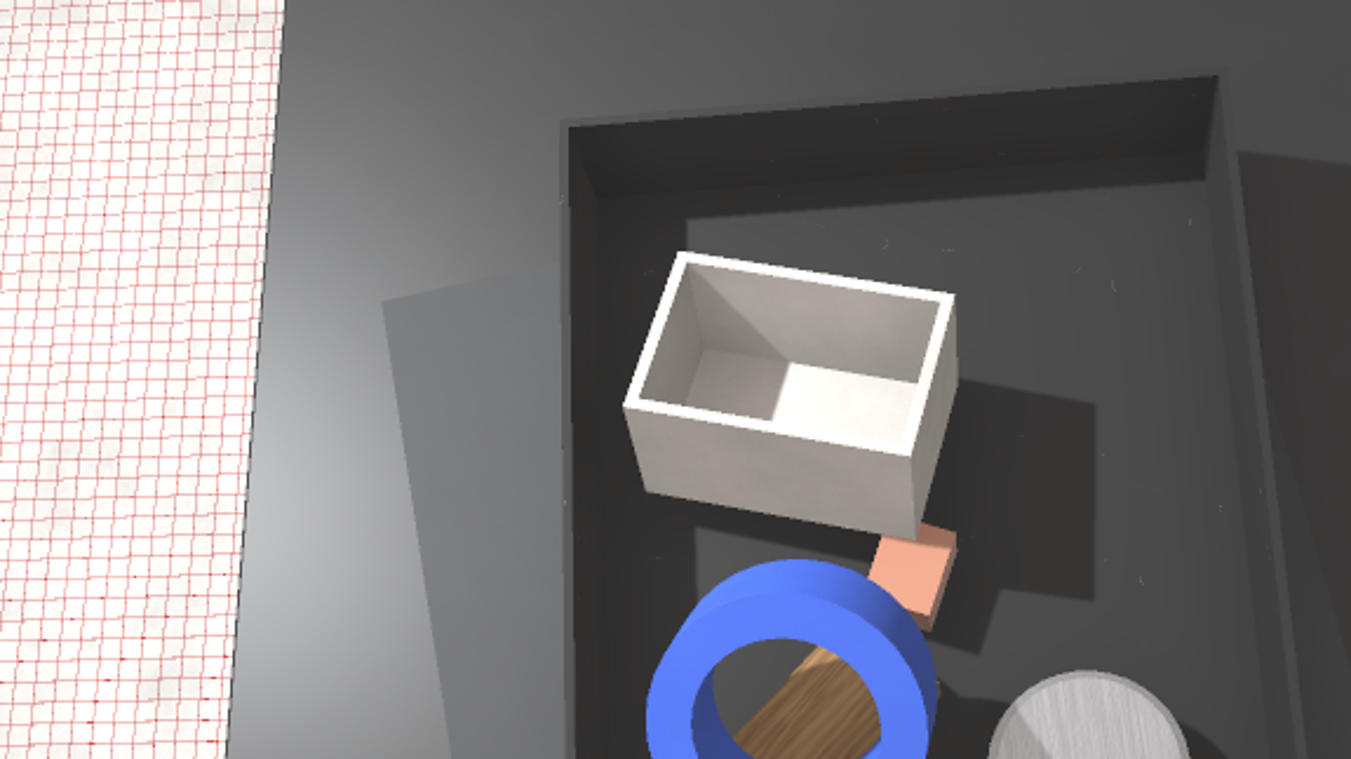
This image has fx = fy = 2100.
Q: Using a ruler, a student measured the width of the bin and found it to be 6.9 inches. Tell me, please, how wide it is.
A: 6.9 inches
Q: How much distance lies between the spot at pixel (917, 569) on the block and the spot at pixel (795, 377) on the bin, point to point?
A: roughly 5.8 inches
